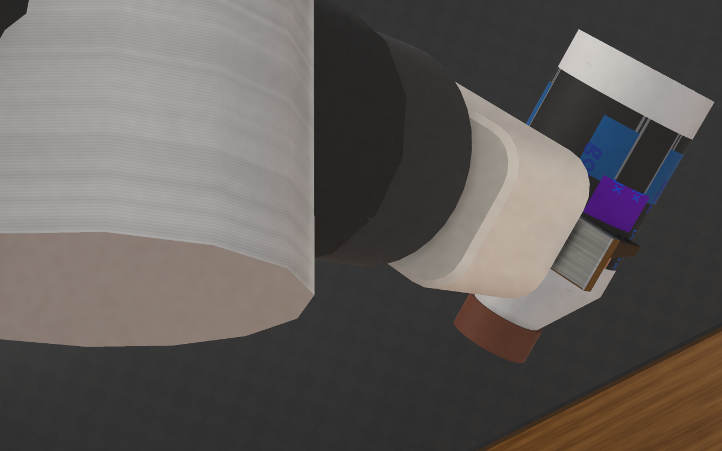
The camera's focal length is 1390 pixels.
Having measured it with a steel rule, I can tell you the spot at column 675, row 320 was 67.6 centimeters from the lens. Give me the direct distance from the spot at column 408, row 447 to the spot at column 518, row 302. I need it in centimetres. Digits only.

24.5

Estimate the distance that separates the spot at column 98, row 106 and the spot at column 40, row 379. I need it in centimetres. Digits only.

46.7

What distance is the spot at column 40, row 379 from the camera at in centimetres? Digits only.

66.5

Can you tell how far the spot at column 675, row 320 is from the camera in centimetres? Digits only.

67.6

